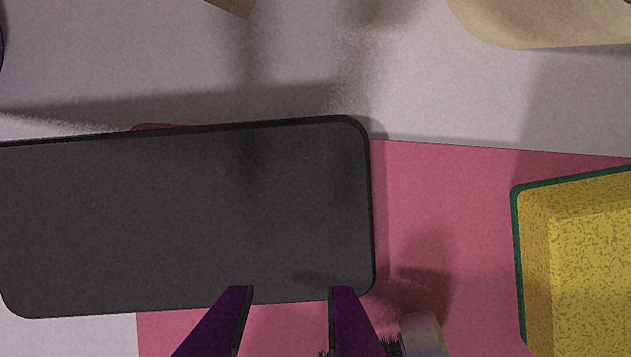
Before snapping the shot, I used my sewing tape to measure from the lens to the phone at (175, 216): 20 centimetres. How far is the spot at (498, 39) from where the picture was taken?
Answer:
16.7 centimetres.
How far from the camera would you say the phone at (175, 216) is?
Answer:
20 centimetres.
